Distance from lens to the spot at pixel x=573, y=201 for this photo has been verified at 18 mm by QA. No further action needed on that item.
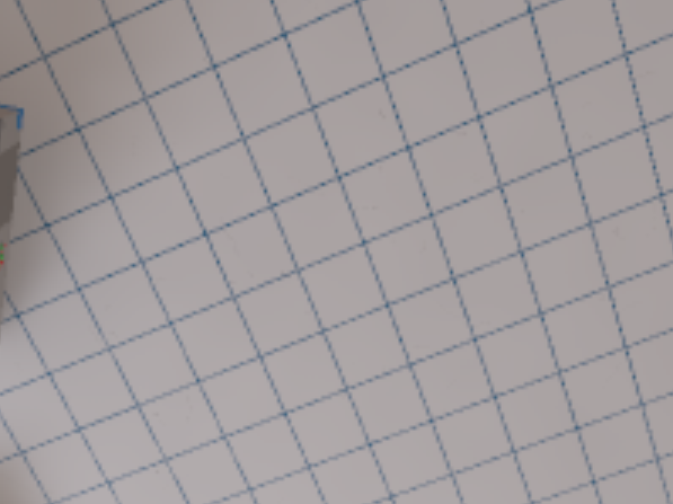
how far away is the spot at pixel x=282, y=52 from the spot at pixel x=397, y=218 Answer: 75 mm
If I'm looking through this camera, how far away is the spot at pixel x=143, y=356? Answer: 356 mm
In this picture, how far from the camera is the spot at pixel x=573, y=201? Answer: That 18 mm doesn't fit this picture. I'd estimate 362 mm.
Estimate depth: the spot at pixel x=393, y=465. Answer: 381 mm
